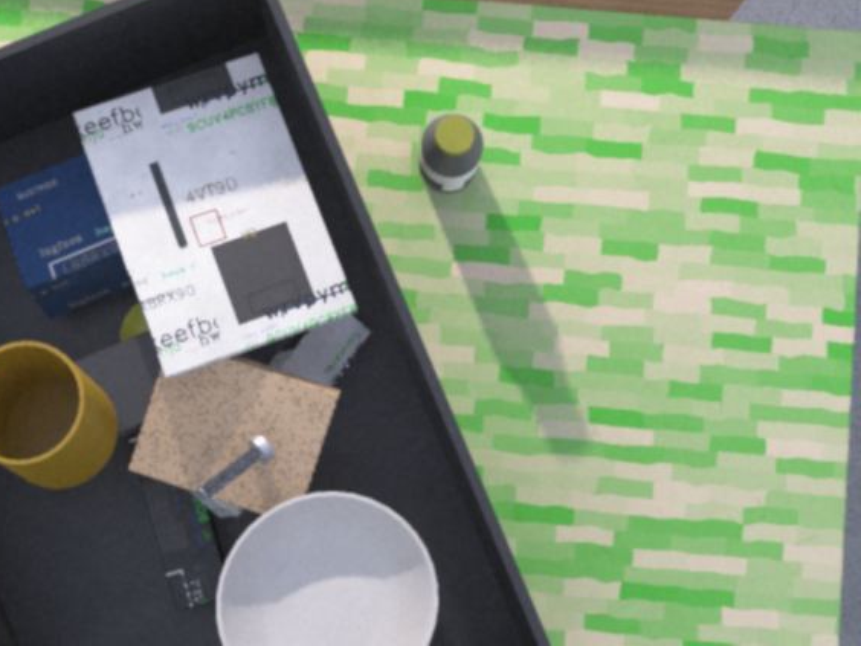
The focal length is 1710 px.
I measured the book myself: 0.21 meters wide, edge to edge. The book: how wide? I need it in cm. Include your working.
Real span ≈ 21.0 cm (given)
There's nothing to calculate: the width is 21.0 cm.
